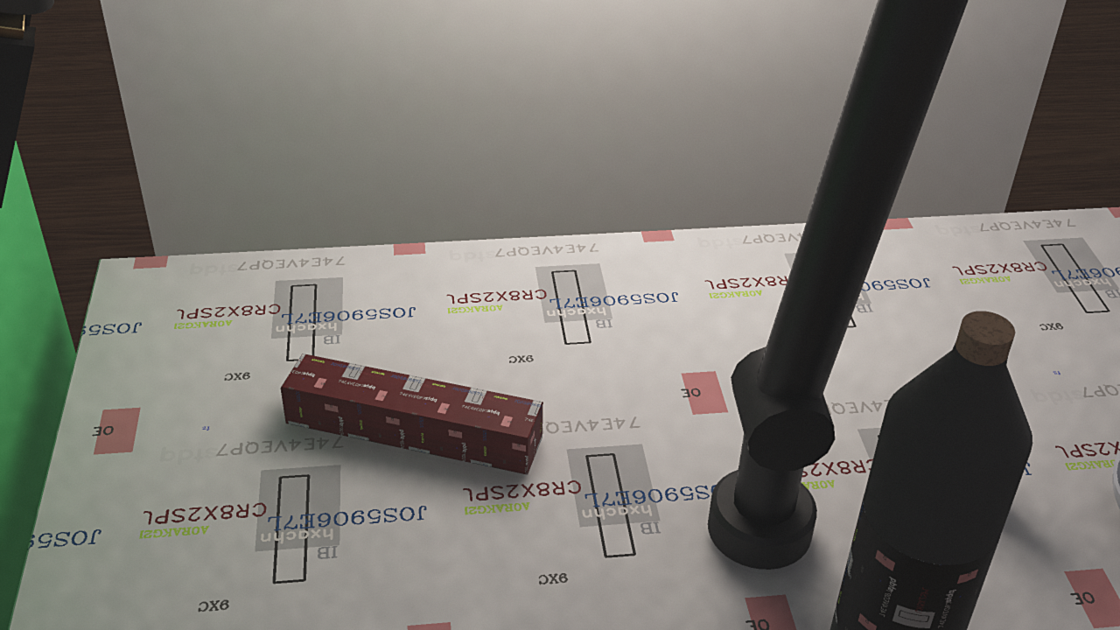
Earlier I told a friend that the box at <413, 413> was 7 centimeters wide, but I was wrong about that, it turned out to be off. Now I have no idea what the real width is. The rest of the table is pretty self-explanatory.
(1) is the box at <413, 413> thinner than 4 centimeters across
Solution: No
